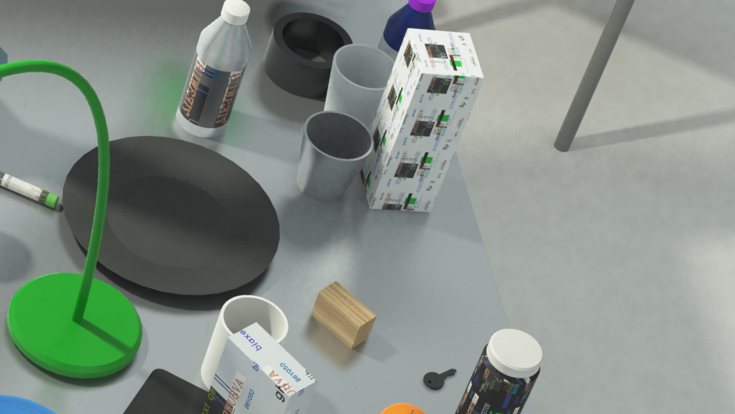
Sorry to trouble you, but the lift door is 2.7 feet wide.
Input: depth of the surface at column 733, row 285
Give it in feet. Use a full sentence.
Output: The camera is separated from the surface at column 733, row 285 by 14.7 feet.
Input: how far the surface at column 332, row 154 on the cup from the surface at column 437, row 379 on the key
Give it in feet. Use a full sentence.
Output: The surface at column 332, row 154 on the cup and the surface at column 437, row 379 on the key are 1.1 feet apart.
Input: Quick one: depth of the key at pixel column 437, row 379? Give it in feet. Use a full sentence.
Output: Along the camera's viewing axis, the key at pixel column 437, row 379 is 9.7 feet out.
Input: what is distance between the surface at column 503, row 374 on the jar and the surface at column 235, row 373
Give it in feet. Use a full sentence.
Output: In the real scene, the surface at column 503, row 374 on the jar and the surface at column 235, row 373 are separated by 1 foot, point to point.
